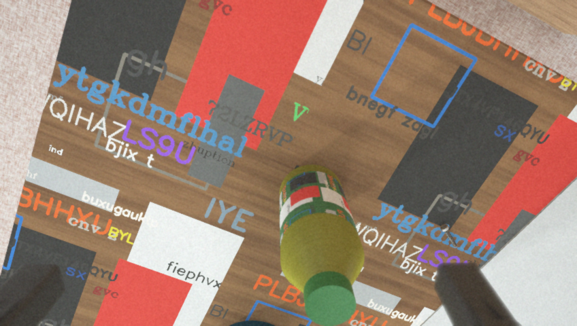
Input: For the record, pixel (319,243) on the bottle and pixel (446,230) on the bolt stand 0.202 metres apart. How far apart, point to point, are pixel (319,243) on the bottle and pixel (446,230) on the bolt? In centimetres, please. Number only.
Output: 20.2
